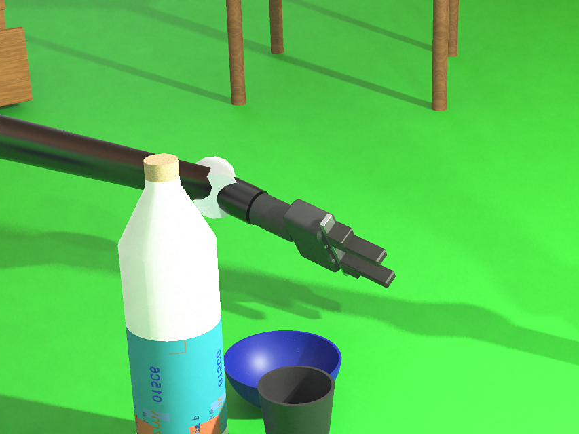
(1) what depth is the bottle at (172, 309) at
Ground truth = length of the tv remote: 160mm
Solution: around 1014mm
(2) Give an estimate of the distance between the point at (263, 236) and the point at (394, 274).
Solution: around 341mm
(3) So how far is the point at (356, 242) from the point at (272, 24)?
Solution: around 1302mm
